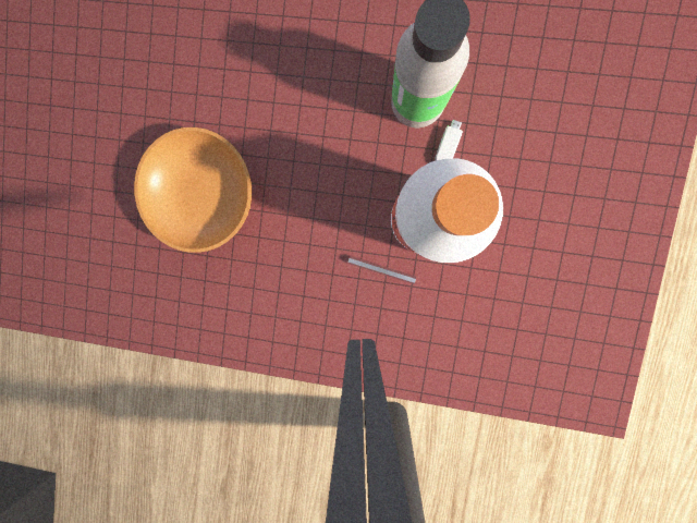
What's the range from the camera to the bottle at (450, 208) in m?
Its depth is about 0.153 m.
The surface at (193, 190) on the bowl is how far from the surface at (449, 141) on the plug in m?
Just about 0.238 m.
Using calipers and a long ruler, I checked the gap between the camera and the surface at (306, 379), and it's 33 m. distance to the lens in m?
It looks closer to 0.305 m, so I'd double-check that 33 m.
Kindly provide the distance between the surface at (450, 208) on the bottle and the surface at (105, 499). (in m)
Around 1.544 m, point to point.
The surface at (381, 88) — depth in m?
The surface at (381, 88) sits about 0.275 m away.
